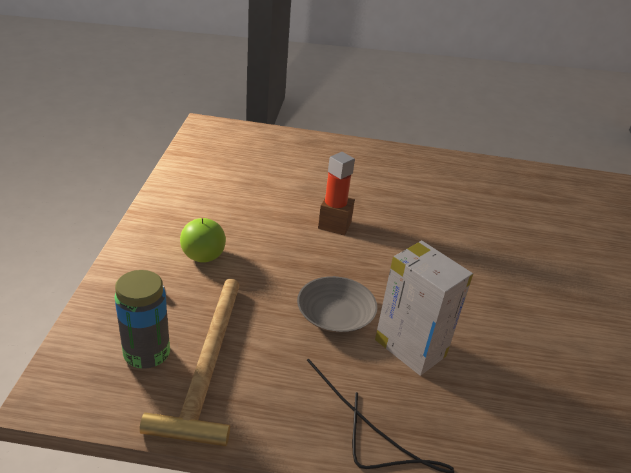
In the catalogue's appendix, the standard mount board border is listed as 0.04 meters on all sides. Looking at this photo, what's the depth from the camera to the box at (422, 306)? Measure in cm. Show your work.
Physical size ≈ 10.8 cm
Edge pixels: (384, 296), (457, 320)
Apparent size = √((457 - 384)² + (320 - 296)²) = 77 px
Focal length ≈ 630 px
Distance from the camera = focal length × physical size / apparent size = 630 × 10.8 / 77 = 88.4 cm
